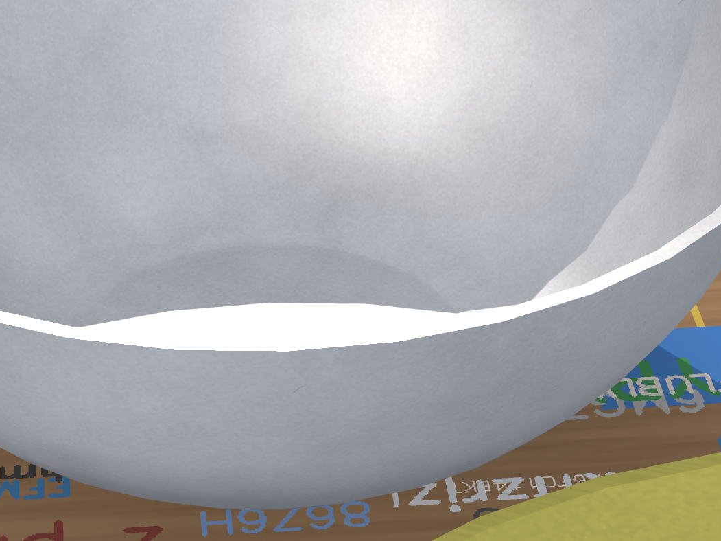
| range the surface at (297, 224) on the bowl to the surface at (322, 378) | 5.9 inches |
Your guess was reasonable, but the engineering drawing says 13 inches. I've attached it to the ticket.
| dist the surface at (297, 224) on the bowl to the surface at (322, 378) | 13 inches |
